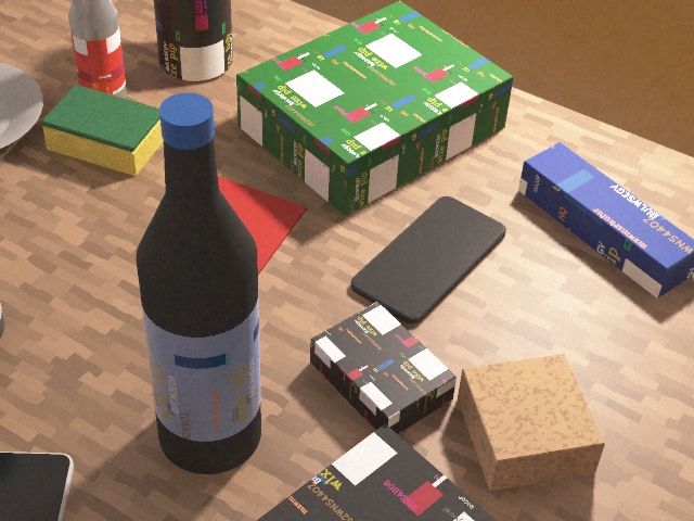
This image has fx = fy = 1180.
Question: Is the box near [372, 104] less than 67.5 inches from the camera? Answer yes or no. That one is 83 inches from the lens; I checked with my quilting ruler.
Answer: no

